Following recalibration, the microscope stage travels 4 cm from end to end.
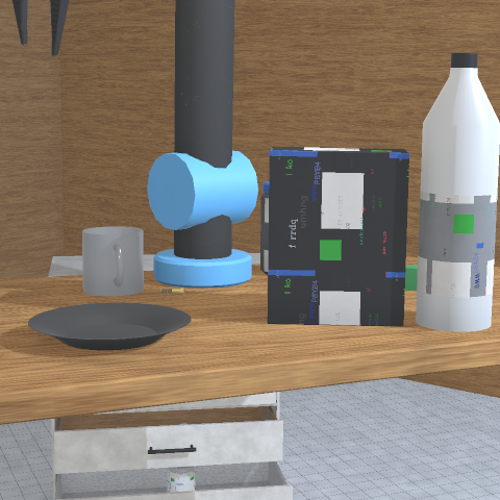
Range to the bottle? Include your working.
Actual span ~ 31.1 cm
Endpoints: (452, 330), (465, 53)
Span in pixels = sqrt((465 - 452)**2 + (330 - 53)**2) = 277 px
Focal length ~ 1040 px
Distance = focal length * actual span / span in pixels = 1040 * 31.1 / 277 = 116.8 cm
